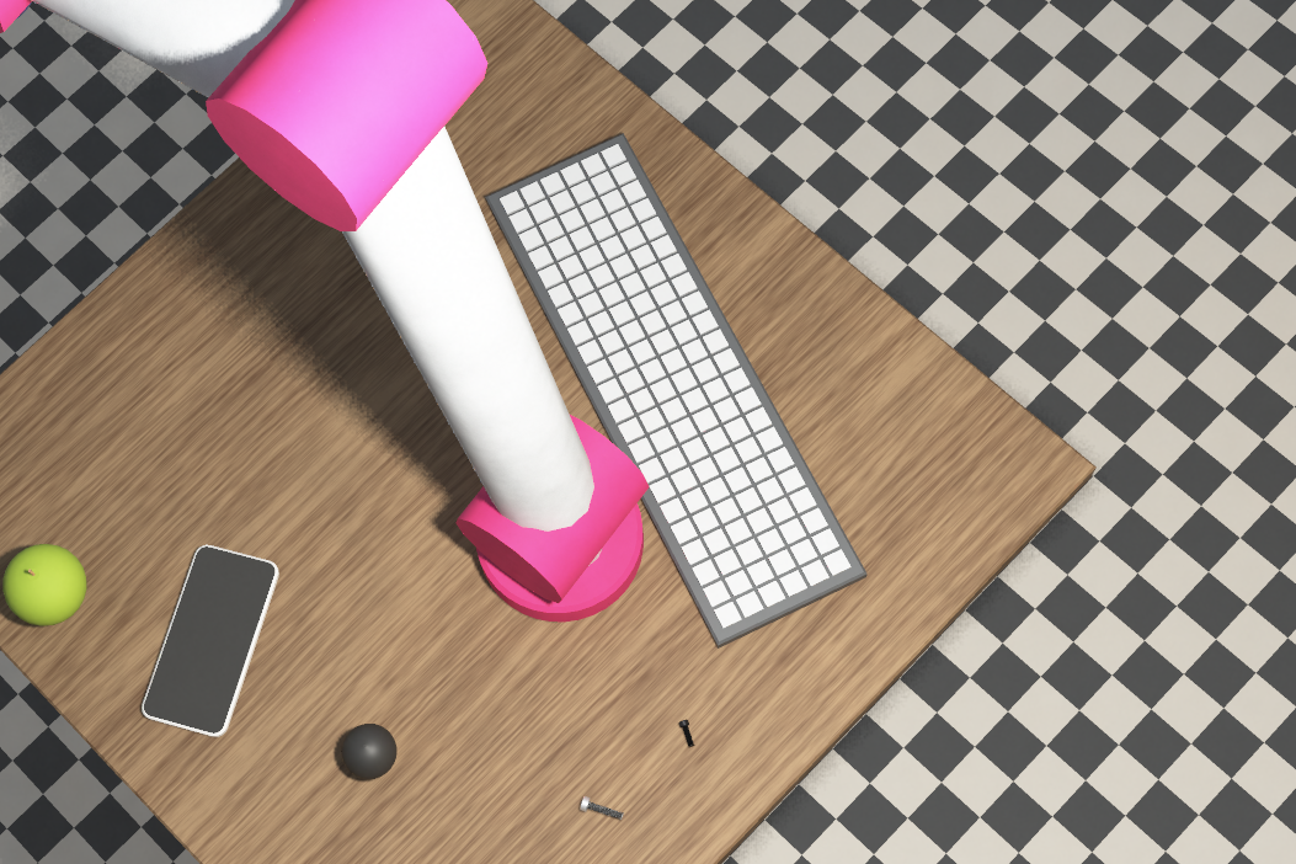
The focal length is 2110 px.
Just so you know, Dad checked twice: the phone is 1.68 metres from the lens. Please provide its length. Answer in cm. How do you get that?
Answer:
Depth ~ 168.0 cm (given)
Edge pixels: (181, 727), (239, 553)
Size in pixels = sqrt((239 - 181)**2 + (727 - 553)**2) = 183 px
True size = depth * size in pixels / focal length = 168.0 * 183 / 2110 = 14.6 cm
